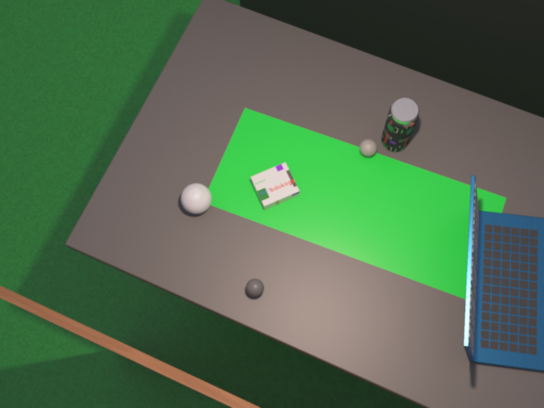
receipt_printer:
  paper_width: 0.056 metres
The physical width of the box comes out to 0.09 metres.
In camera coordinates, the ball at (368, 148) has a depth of 1.49 metres.
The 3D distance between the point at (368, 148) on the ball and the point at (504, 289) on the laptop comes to 0.41 metres.
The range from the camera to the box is 1.48 metres.
